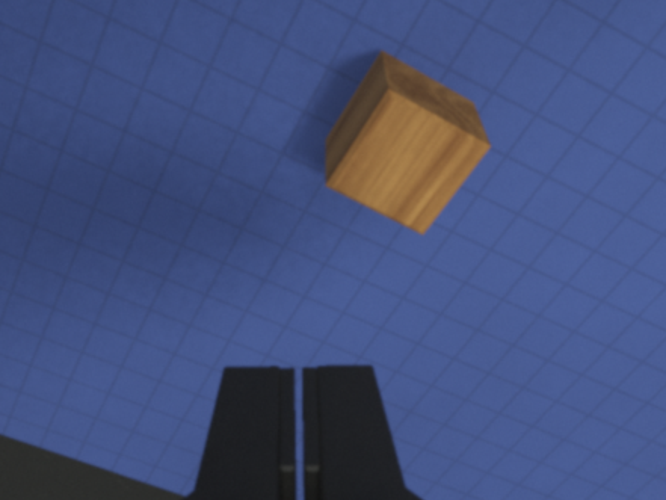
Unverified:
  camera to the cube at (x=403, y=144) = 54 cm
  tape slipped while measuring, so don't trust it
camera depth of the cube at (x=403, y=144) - 19 cm.
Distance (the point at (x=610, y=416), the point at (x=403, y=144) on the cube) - 15 cm.
